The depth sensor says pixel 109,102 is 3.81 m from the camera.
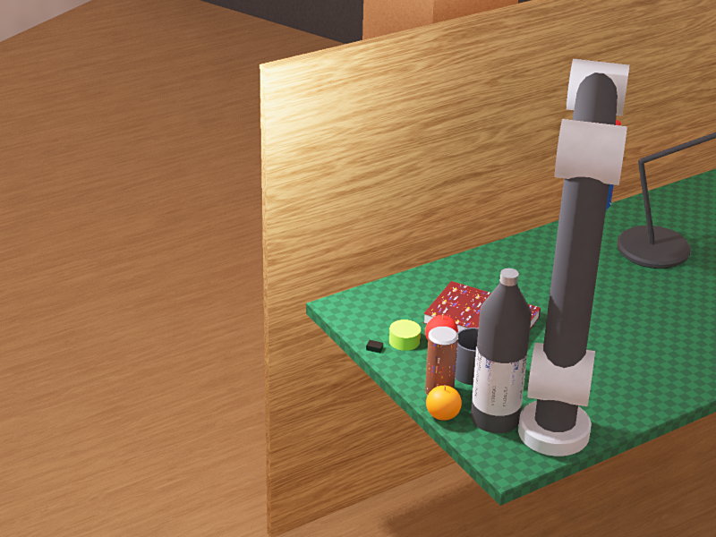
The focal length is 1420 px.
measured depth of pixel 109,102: 3.81 m
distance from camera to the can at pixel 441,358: 1.85 m
